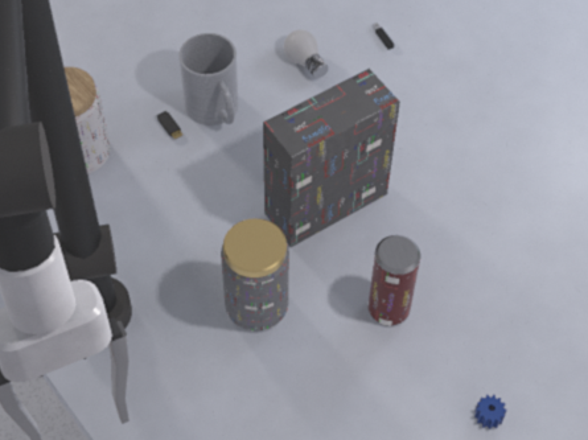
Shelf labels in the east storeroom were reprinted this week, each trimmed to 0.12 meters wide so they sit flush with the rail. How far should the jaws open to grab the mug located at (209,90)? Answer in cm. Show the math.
Distance ≈ 151.6 cm
Endpoints: (181, 81), (237, 77)
Apparent size = sqrt((237 - 181)^2 + (81 - 77)^2) = 56 px
Focal length ≈ 1120 px
Real size = distance * apparent size / focal length = 151.6 * 56 / 1120 = 7.6 cm
